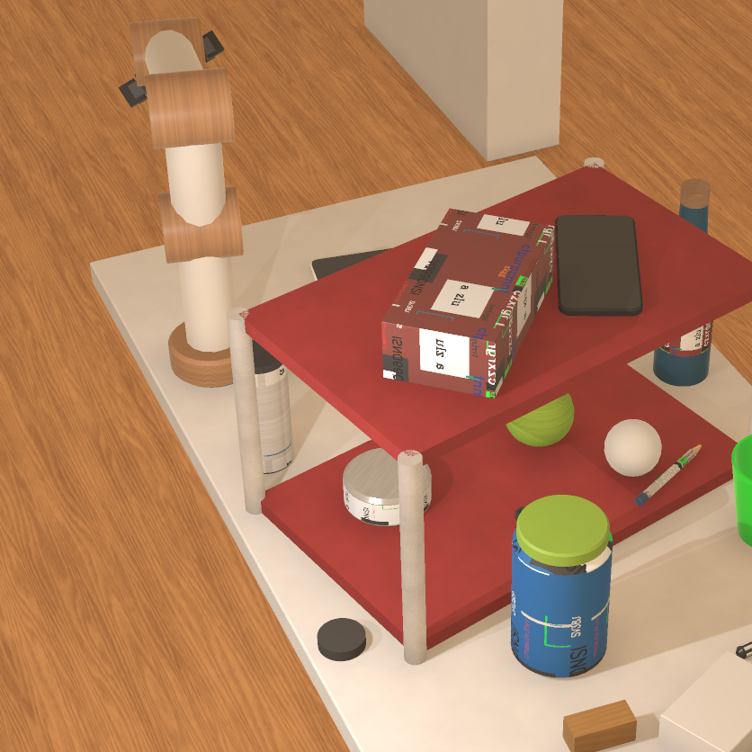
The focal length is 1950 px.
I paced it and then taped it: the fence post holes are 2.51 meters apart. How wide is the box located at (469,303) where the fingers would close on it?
0.11 meters.
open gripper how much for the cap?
0.04 meters.
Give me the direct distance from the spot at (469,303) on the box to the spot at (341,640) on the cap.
0.33 meters.
